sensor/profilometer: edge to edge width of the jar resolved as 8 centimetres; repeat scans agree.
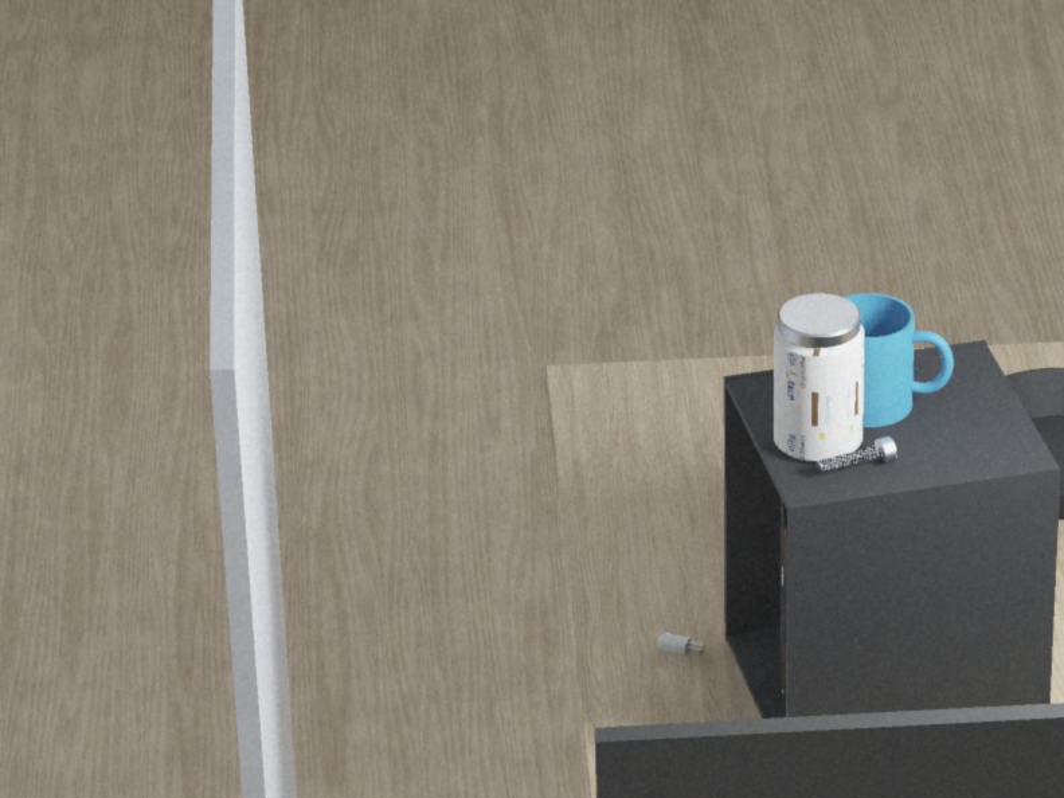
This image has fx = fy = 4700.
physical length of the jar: 15 centimetres
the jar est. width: 8 centimetres
